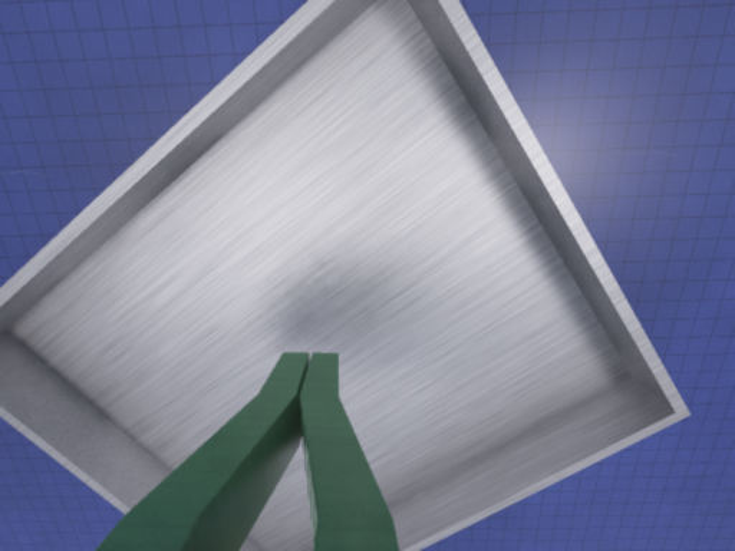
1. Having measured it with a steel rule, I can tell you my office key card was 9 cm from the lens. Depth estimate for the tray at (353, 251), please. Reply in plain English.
Relative to the camera, the tray at (353, 251) sits at a depth of 15.3 cm.
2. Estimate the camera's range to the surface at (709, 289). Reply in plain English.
The camera sees the surface at (709, 289) at a depth of 16 cm.
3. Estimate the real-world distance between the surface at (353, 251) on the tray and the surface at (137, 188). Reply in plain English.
From the surface at (353, 251) on the tray to the surface at (137, 188) it is 8.5 cm.
